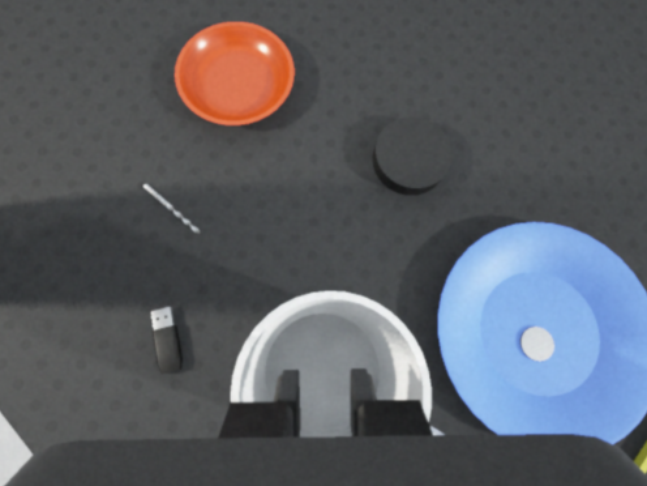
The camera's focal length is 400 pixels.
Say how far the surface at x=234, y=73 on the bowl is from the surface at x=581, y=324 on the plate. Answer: 29.8 cm
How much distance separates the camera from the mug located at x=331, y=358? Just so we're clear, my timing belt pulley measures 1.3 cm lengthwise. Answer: 25.1 cm
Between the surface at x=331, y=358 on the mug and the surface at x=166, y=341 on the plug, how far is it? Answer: 10.3 cm
